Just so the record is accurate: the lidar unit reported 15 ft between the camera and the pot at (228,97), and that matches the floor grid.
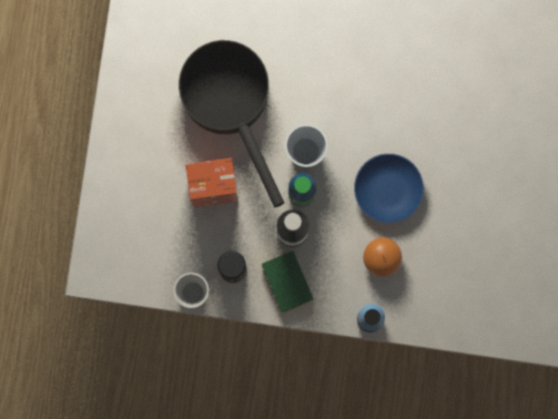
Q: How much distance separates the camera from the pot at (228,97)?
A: 15 ft
